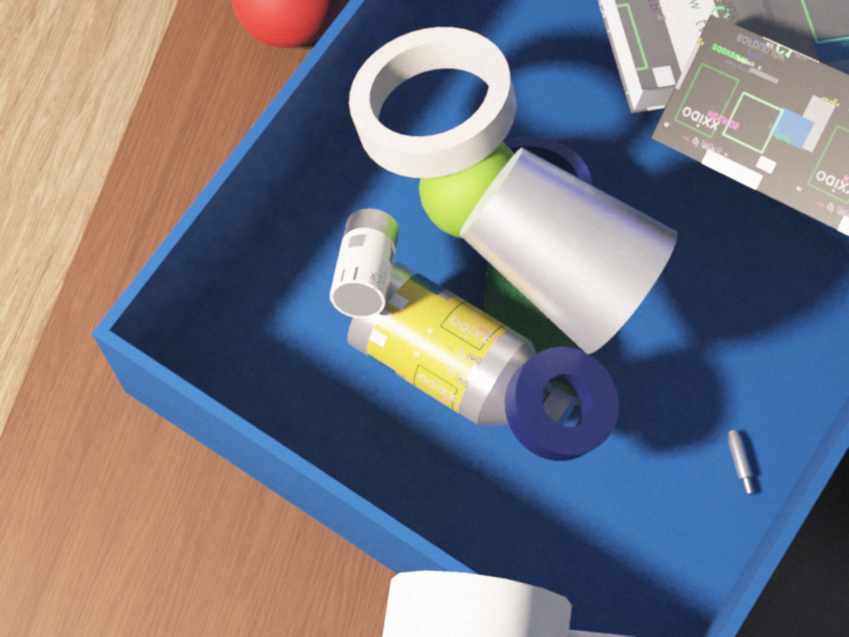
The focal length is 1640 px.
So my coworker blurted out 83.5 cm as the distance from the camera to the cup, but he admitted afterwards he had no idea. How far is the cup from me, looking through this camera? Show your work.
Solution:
Actual span ≈ 11.0 cm
Edges: (488, 188), (642, 300)
Apparent span = √((642 - 488)² + (300 - 188)²) = 190 px
Distance from the camera = focal length · actual span / apparent span = 1640 · 11.0 / 190 = 94.9 cm
